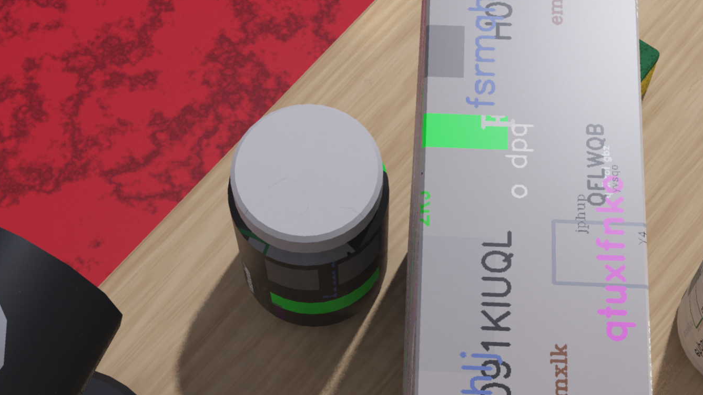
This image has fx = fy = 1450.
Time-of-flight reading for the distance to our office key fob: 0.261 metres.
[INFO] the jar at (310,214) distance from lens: 0.57 metres
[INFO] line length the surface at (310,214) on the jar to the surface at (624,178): 0.245 metres
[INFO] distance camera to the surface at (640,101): 0.347 metres
